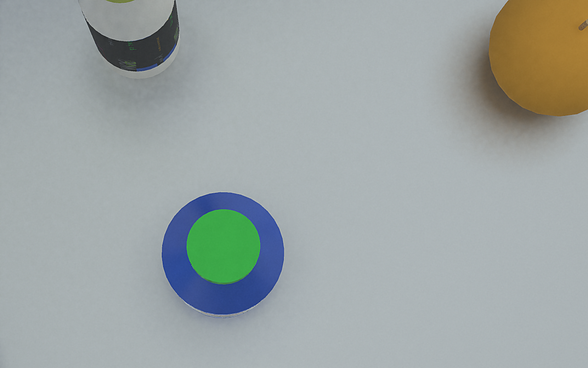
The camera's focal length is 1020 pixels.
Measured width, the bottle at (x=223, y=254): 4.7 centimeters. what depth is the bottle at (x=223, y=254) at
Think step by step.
Physical size = 4.7 cm, as given
Opposite edges: (179, 297), (266, 210)
Size in pixels = sqrt((266 - 179)^2 + (297 - 210)^2) = 123 px
Distance from the camera = focal length * physical size / size in pixels = 1020 * 4.7 / 123 = 39.0 cm
